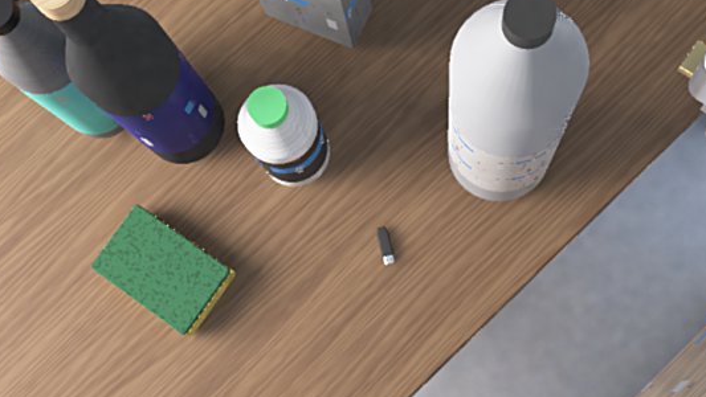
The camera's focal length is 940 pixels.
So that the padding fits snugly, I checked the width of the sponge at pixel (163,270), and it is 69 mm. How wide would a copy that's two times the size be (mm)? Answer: That would be 138 mm.
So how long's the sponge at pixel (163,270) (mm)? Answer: 109 mm.
